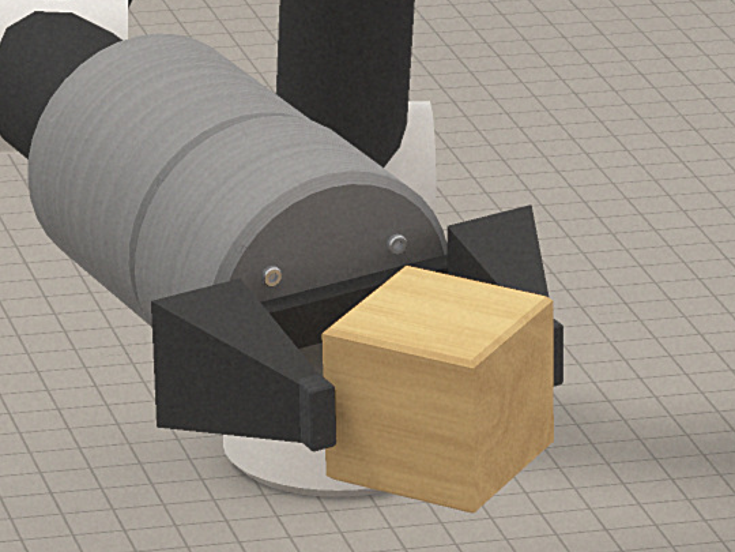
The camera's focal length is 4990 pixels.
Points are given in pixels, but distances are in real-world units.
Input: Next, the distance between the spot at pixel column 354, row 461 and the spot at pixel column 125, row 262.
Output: 4 inches
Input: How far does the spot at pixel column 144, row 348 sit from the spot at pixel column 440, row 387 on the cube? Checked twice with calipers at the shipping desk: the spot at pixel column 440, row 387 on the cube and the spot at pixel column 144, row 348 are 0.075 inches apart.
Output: 0.075 inches can't be right. It looks like about 20.4 inches.
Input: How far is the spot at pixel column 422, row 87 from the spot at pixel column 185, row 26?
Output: 4.5 inches
